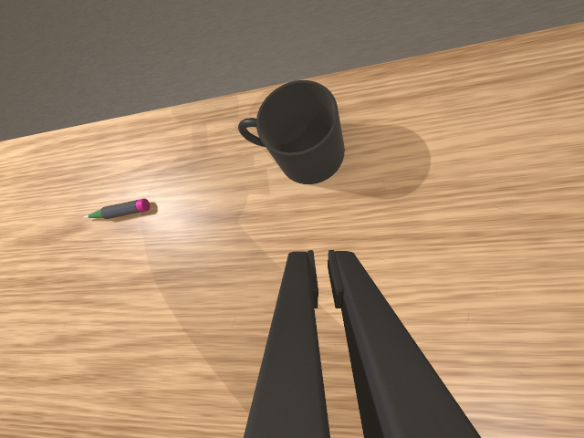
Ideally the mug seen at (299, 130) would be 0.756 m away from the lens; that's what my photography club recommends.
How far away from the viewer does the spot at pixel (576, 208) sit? 0.305 m
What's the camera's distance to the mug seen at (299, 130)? 0.401 m
